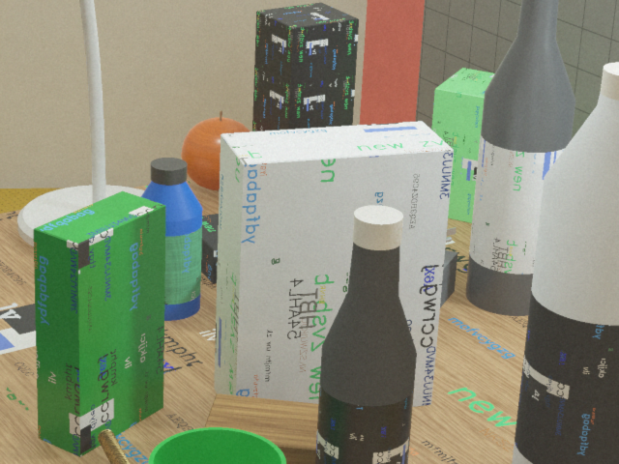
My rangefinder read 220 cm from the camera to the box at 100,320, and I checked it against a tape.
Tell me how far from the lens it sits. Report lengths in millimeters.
2200mm
